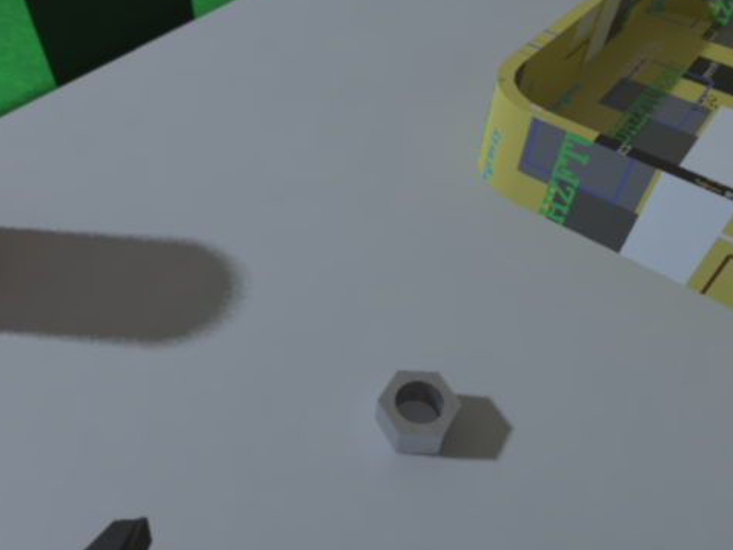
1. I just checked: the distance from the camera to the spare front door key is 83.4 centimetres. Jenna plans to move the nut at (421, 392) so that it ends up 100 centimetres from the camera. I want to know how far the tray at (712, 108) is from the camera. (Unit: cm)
22.9 centimetres
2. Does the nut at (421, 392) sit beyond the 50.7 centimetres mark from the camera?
no
